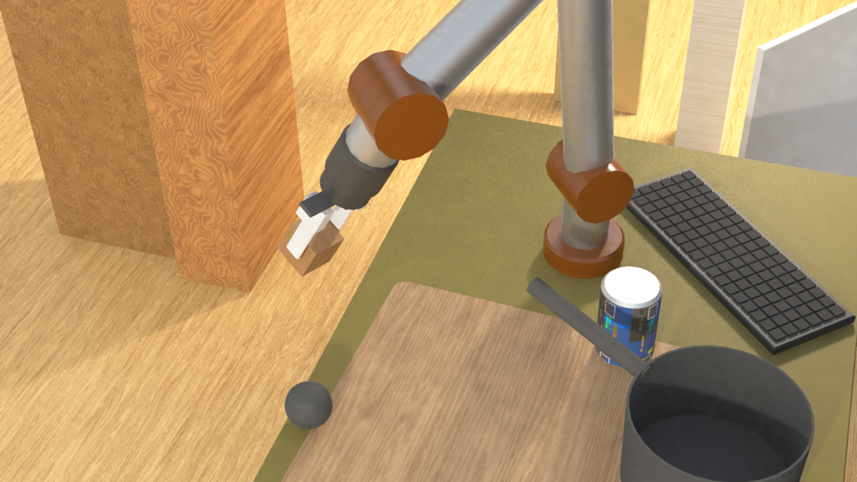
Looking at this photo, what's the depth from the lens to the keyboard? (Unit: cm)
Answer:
In camera coordinates, the keyboard has a depth of 169 centimetres.
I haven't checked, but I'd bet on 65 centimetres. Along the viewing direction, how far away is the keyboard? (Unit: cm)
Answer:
The keyboard is at a depth of 169 centimetres.
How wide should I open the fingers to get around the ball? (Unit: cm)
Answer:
The width across the ball works out to 6 centimetres.
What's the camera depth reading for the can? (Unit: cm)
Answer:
Seen from the camera, the can lies at a depth of 149 centimetres.
